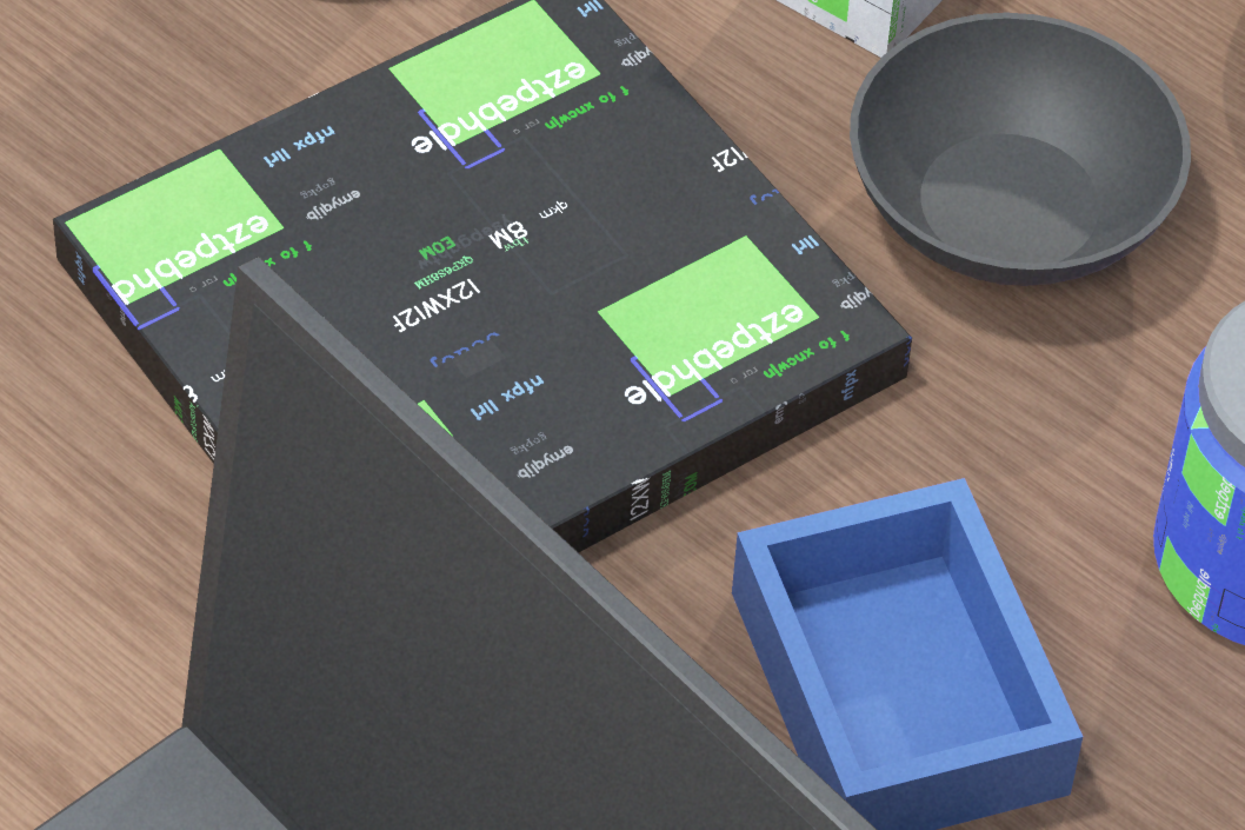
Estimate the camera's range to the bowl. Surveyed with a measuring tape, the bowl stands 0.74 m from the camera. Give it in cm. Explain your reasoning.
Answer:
Distance = 74.0 cm (as stated)
No estimate is needed, so the answer is 74.0 cm.
